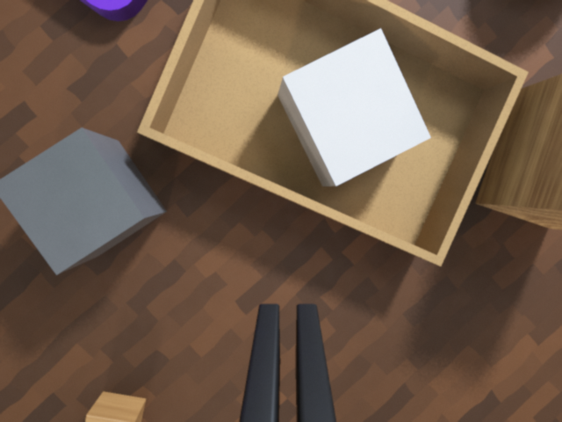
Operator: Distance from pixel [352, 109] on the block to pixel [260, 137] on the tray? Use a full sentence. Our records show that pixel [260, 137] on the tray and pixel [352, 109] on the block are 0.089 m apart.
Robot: Measured point to point, pixel [260, 137] on the tray and pixel [352, 109] on the block are 0.089 m apart.
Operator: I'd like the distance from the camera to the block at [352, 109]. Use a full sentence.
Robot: The distance from the camera to the block at [352, 109] is 0.296 m.
